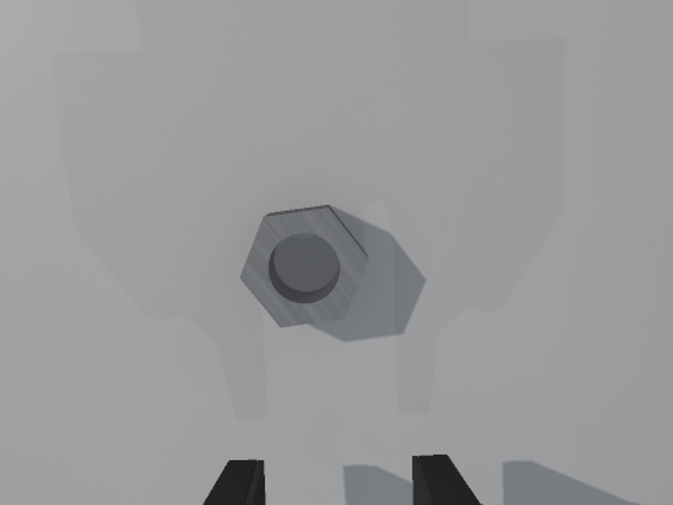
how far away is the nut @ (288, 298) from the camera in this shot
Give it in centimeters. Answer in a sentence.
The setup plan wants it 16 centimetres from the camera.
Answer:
It's roughly 13.4 centimetres from the lens.
